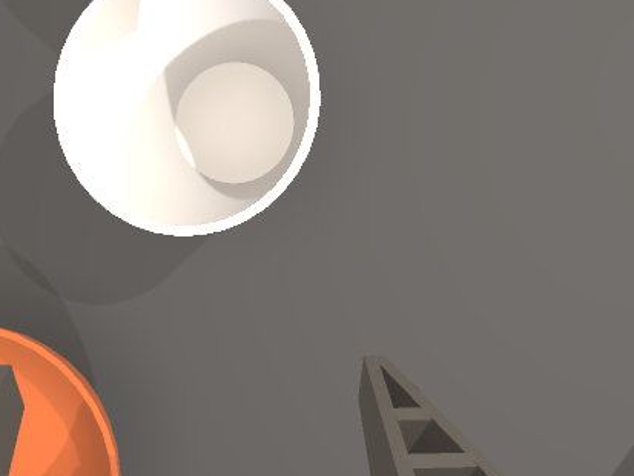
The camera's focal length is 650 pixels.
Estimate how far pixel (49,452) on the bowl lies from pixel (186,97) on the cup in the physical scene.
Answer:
approximately 190mm
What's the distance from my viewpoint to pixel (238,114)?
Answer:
approximately 297mm
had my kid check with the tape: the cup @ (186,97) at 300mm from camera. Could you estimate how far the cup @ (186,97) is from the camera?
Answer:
300mm
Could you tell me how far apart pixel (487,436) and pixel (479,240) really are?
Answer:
approximately 91mm
